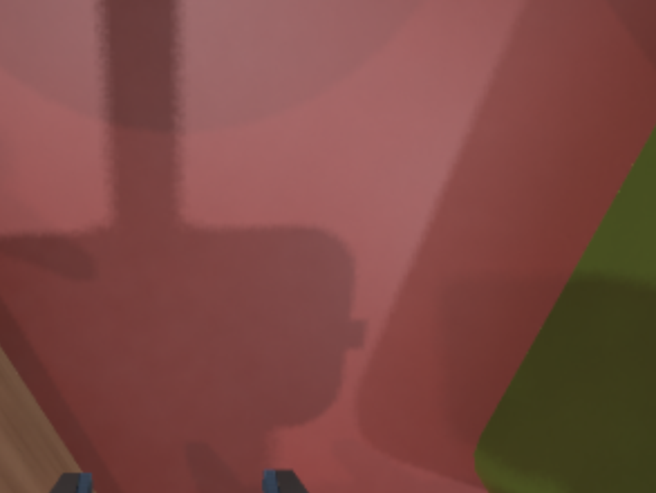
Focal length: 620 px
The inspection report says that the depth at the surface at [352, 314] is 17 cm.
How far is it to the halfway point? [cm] 8.5cm
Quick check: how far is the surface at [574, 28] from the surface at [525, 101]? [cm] 1.7cm
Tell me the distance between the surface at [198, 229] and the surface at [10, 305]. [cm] 5.1cm
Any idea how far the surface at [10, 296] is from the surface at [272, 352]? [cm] 7cm
